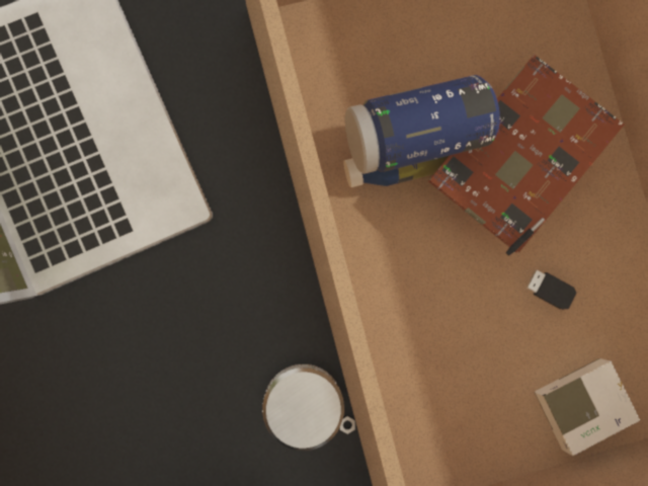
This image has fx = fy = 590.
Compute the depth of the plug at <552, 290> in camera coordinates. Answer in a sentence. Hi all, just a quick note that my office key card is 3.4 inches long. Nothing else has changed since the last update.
The distance from the camera to the plug at <552, 290> is 25.7 inches.
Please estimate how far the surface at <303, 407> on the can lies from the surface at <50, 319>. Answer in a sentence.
The distance from the surface at <303, 407> on the can to the surface at <50, 319> is 11.3 inches.
